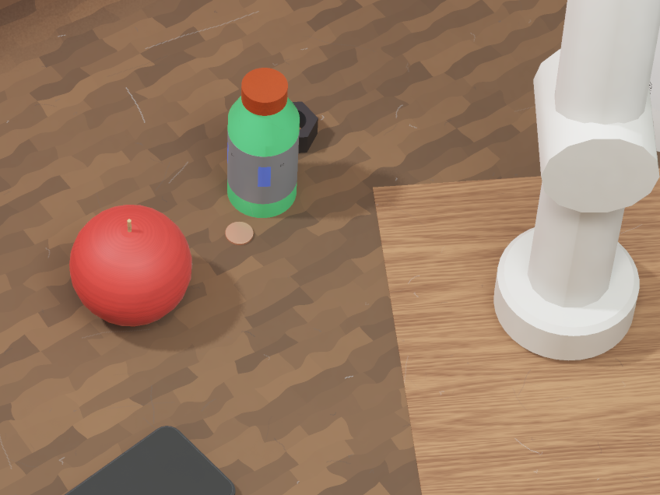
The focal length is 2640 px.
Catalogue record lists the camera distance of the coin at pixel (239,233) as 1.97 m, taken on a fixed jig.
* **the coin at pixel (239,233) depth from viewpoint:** 1.97 m.
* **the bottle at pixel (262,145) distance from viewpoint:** 1.92 m.
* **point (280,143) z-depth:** 1.92 m.
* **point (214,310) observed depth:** 1.93 m.
